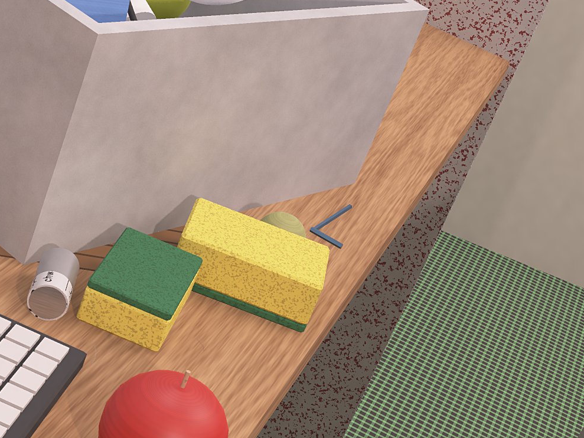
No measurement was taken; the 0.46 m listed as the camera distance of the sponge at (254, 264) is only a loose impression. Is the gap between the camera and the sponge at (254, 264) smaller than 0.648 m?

no

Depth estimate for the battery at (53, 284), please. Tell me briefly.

About 0.864 m.

